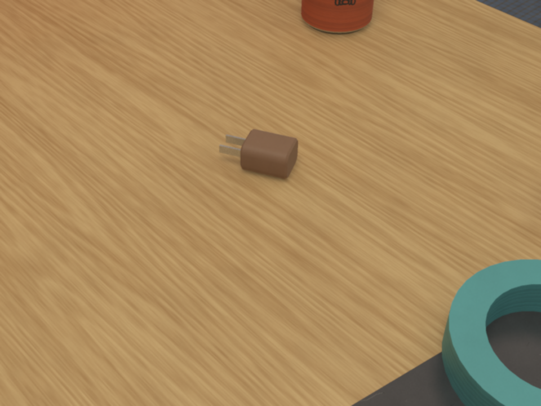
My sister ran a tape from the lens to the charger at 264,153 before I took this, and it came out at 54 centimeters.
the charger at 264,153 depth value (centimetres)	54
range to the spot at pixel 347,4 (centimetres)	68.2
